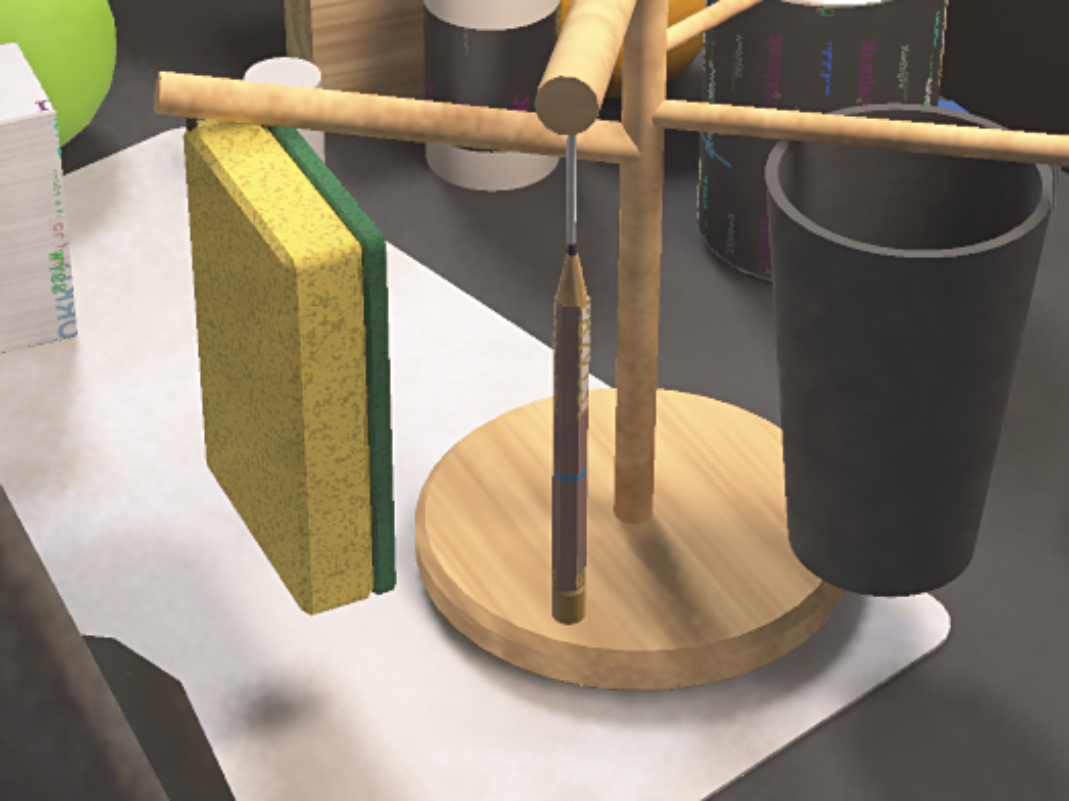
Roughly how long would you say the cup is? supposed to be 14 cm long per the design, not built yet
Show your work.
Depth ≈ 78.1 cm
Endpoints: (870, 595), (912, 152)
Apparent span = sqrt((912 - 870)^2 + (595 - 152)^2) = 445 px
Focal length ≈ 3060 px
Actual span = depth * apparent span / focal length = 78.1 * 445 / 3060 = 11.4 cm
